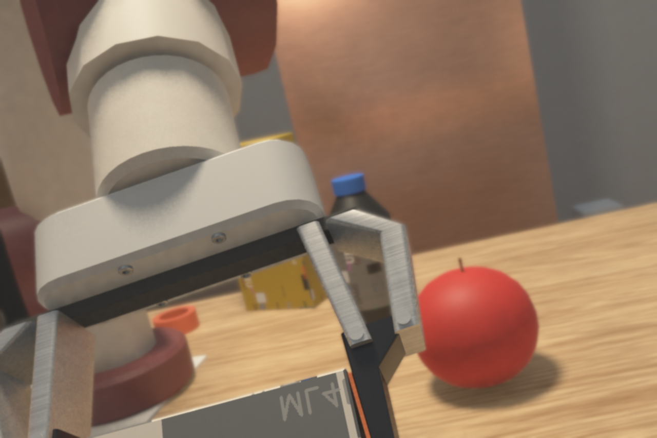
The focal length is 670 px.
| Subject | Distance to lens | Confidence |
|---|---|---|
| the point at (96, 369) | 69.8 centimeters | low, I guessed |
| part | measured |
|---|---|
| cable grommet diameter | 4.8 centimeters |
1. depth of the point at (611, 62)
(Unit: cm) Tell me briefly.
Roughly 316.6 centimeters from the viewpoint.
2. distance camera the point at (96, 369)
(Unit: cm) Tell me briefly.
About 53.5 centimeters from the camera.
